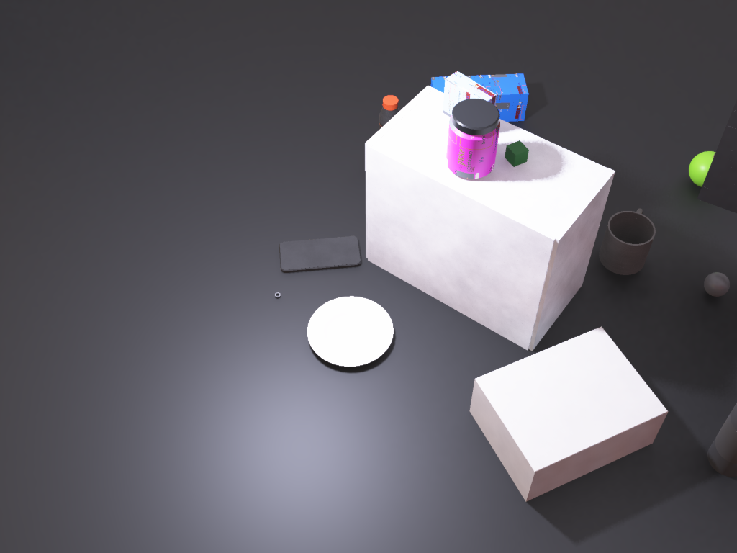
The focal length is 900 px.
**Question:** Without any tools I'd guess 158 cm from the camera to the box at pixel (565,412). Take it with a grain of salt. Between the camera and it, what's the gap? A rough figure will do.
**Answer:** 133 cm

